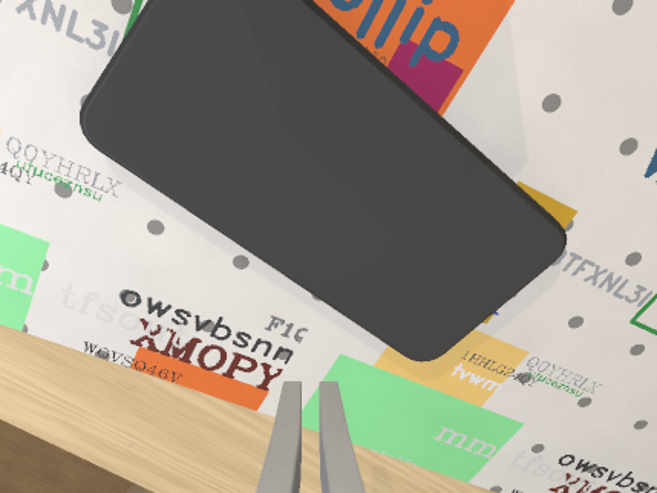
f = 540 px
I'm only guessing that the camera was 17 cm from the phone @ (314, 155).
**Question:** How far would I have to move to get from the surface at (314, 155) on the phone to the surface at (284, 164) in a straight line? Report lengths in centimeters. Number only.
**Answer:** 1

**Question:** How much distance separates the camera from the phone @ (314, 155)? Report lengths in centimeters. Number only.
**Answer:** 15

